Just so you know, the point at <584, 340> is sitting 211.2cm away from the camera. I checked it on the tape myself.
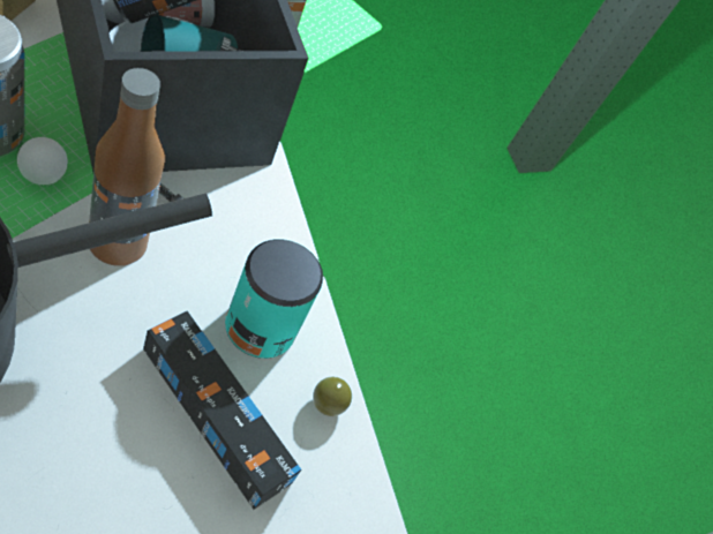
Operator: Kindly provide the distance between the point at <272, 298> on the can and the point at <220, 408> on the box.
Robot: Approximately 11cm
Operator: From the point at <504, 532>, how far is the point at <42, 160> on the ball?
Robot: Approximately 126.6cm
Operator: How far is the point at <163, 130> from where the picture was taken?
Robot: Approximately 90.2cm
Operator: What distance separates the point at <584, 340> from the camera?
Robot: 211.2cm
